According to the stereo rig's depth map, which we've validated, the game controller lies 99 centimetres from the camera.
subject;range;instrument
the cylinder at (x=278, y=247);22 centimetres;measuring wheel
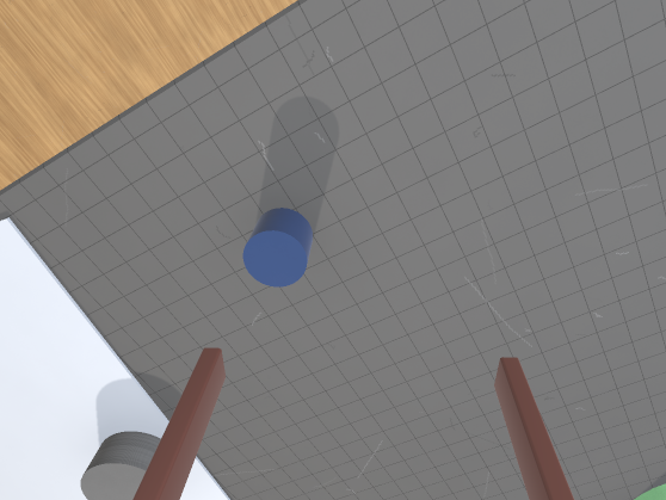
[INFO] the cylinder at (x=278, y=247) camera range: 22 centimetres
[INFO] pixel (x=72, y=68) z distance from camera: 93 centimetres
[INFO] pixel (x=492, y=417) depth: 29 centimetres
